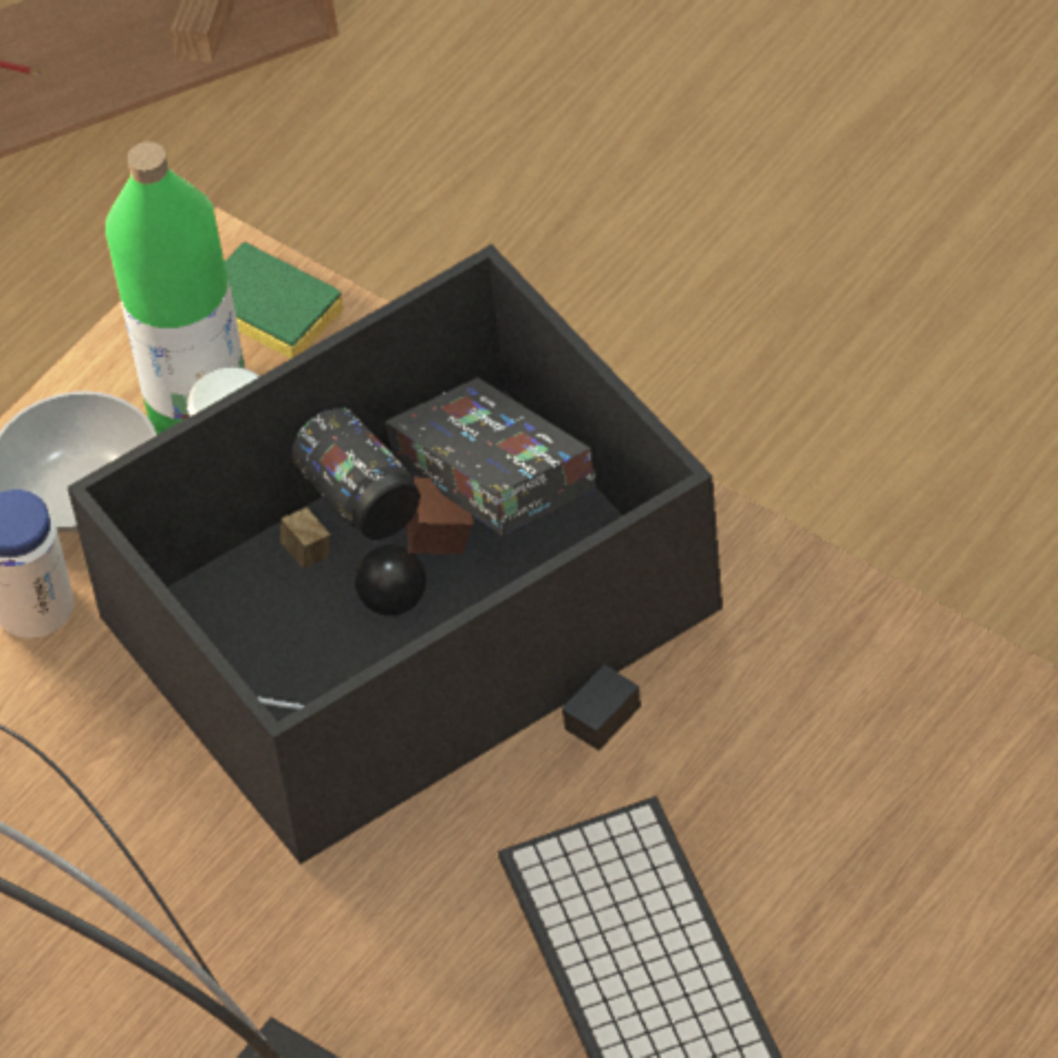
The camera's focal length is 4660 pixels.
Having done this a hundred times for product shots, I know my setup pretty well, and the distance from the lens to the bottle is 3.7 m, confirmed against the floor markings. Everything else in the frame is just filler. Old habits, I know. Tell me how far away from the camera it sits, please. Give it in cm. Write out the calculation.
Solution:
Depth ≈ 370.0 cm, as given
Answer: 370.0 cm
